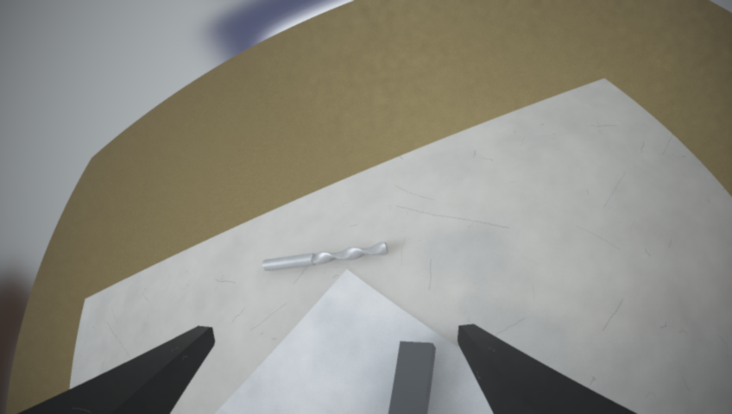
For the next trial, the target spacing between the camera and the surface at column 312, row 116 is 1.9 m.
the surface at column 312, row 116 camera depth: 2.108 m.
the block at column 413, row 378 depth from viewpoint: 0.166 m.
